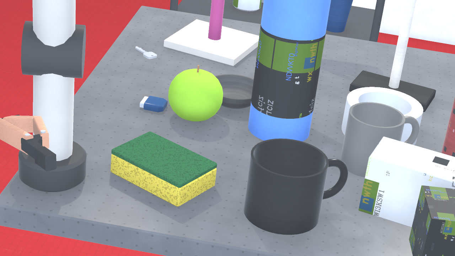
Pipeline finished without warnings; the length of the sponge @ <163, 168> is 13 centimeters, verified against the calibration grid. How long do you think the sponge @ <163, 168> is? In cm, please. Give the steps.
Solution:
Physical span ≈ 13.0 cm (given)
Answer: 13.0 cm
